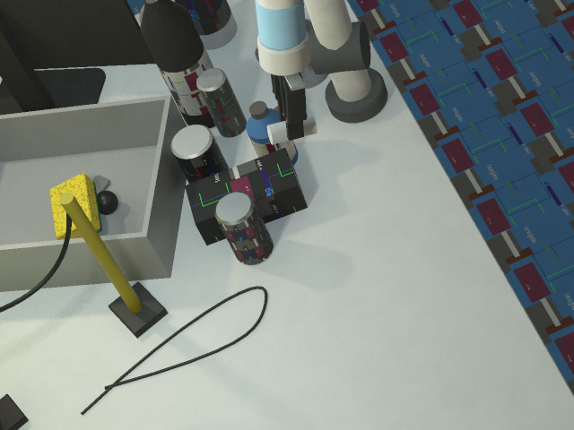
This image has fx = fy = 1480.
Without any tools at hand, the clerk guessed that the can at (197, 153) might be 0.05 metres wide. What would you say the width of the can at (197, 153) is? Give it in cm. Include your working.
Depth ≈ 247.4 cm
Edge pixels: (178, 162), (216, 143)
Apparent size = √((216 - 178)² + (162 - 143)²) = 42 px
Actual size = depth × apparent size / focal length = 247.4 × 42 / 1480 = 7.0 cm
